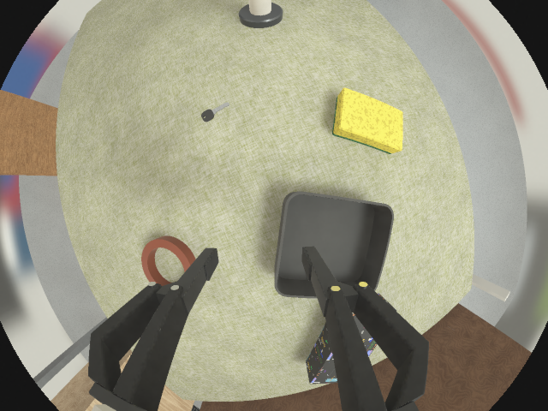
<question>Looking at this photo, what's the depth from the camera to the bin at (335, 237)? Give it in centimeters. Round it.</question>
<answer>27 centimetres</answer>
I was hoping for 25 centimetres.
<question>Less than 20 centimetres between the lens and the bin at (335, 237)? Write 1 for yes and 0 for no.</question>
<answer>0</answer>
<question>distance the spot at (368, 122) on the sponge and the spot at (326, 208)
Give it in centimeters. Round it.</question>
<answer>15 centimetres</answer>
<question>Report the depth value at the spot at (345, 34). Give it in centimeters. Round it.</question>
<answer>24 centimetres</answer>
